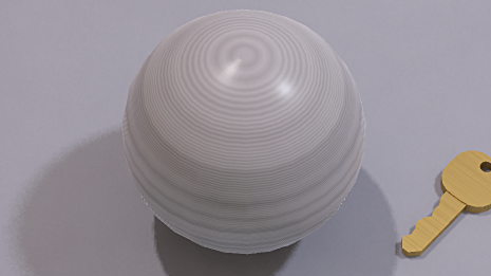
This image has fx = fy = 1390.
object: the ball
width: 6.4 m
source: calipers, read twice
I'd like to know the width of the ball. Roughly 6.4 cm. The 6.4 m figure must have the wrong number or unit.
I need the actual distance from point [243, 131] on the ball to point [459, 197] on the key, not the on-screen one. 8.7 cm.
